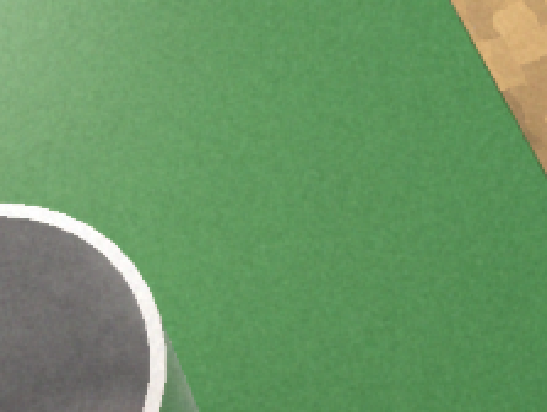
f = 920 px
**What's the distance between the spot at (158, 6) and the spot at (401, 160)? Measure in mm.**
112

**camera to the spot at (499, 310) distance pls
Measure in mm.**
282

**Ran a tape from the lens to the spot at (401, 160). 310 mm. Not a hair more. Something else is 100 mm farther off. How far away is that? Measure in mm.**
410

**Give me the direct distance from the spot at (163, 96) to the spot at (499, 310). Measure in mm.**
137

